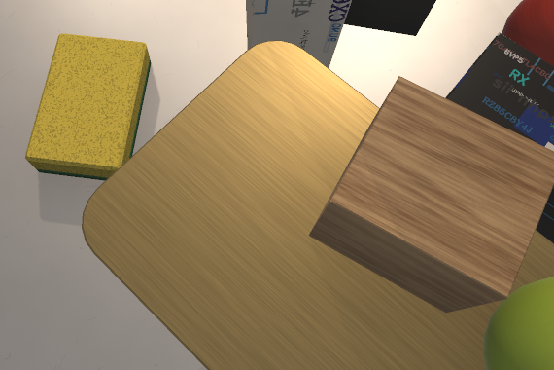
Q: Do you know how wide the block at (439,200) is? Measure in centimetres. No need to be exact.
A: 7
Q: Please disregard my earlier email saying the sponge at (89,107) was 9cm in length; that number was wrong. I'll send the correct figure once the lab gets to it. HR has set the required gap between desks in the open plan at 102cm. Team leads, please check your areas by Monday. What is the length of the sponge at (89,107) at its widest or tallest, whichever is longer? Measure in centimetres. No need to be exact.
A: 10
